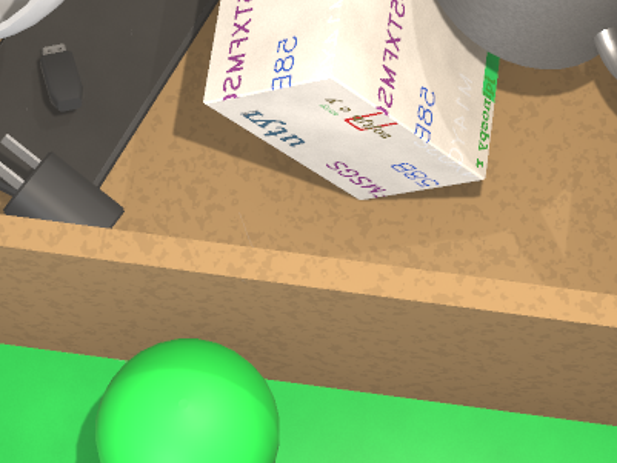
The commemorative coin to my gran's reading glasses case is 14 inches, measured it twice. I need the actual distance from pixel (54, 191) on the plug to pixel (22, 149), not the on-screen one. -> Approx. 0.9 inches.
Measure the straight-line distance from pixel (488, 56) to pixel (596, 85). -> Approx. 2.7 inches.
